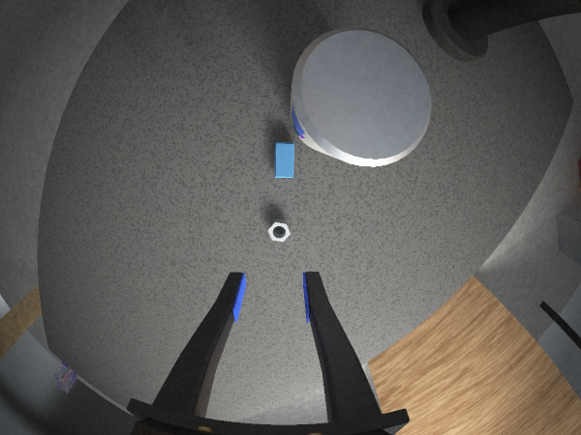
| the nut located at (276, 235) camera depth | 23 centimeters |
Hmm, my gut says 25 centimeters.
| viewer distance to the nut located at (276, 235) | 23 centimeters |
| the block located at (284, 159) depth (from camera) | 20 centimeters |
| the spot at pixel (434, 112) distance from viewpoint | 19 centimeters |
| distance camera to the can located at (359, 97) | 9 centimeters |
